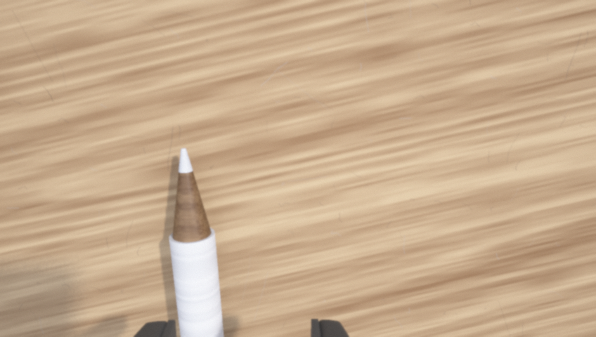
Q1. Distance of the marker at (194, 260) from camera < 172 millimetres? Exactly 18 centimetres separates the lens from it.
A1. no

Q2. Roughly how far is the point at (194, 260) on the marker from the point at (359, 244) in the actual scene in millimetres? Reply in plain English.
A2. It comes to 77 millimetres.

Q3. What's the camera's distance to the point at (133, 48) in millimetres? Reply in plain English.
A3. 176 millimetres from the camera.

